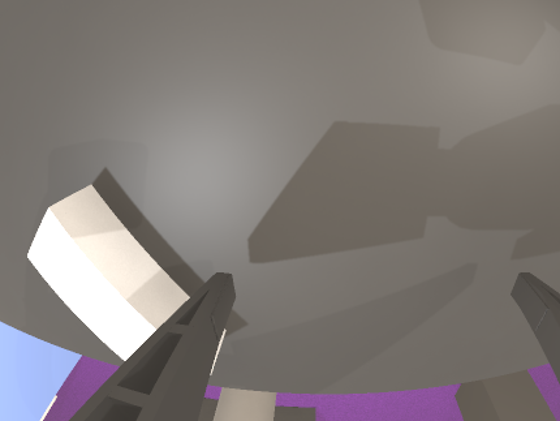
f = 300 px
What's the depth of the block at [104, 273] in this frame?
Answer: 3.6 inches
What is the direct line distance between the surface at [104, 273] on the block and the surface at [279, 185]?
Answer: 2.7 inches
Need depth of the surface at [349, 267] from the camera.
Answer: 4.2 inches
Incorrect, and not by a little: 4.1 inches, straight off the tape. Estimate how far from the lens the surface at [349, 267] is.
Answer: 4.1 inches
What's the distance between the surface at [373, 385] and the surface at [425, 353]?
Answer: 1.3 inches
